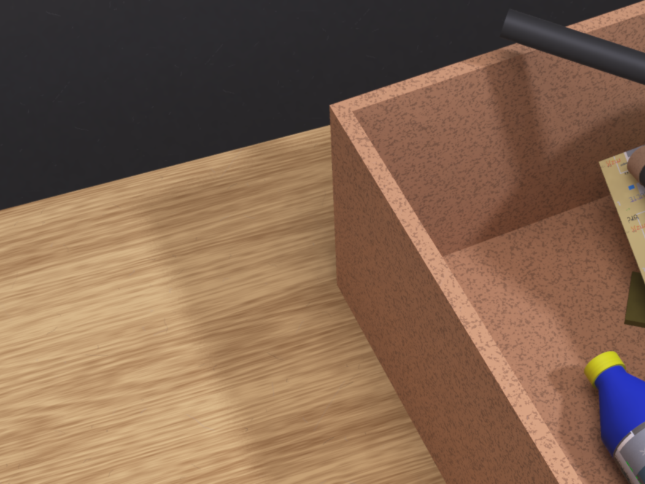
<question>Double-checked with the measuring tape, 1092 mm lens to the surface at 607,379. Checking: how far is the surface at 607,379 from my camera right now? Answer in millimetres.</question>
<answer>1092 mm</answer>
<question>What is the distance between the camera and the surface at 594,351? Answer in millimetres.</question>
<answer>1162 mm</answer>
